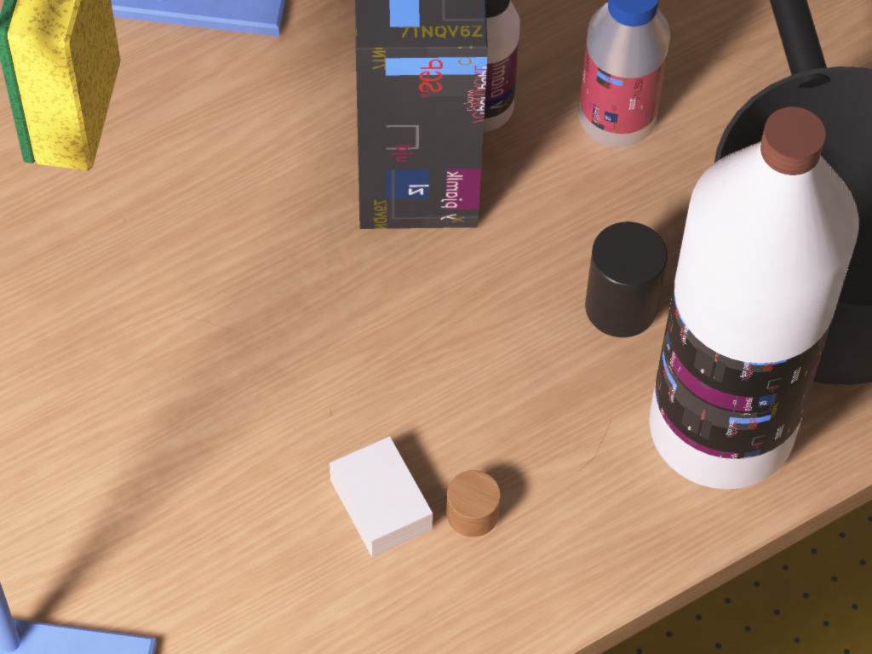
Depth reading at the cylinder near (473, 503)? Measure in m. 1.44
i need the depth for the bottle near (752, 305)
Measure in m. 1.29
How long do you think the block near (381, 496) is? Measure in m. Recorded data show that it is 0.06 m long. 0.06
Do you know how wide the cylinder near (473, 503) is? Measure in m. 0.03
